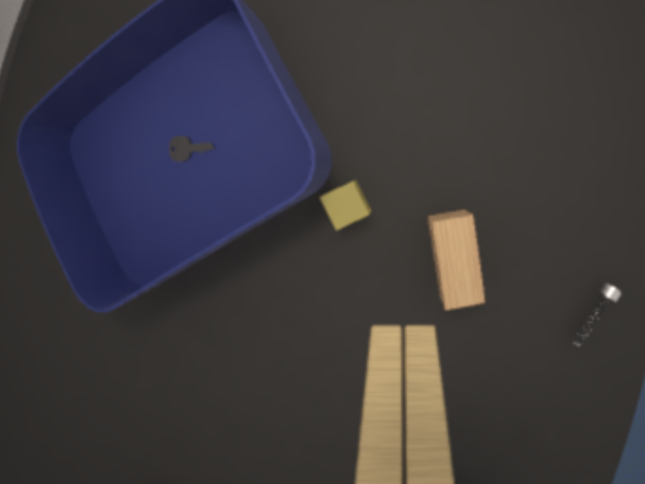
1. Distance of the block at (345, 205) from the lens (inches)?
12.9 in
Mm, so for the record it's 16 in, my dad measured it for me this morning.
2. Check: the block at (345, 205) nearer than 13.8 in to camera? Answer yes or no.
no
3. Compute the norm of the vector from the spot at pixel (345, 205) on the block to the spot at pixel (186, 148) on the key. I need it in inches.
7.4 in
